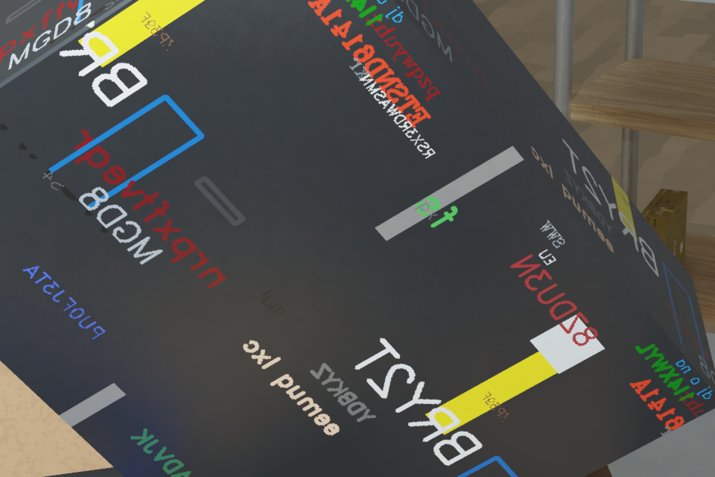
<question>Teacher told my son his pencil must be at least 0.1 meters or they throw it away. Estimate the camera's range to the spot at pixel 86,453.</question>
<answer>0.789 meters.</answer>
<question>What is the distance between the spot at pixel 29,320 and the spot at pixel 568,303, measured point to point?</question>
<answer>0.144 meters.</answer>
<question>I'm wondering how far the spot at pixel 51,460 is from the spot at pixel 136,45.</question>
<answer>0.296 meters.</answer>
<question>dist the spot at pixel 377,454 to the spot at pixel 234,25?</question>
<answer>0.143 meters.</answer>
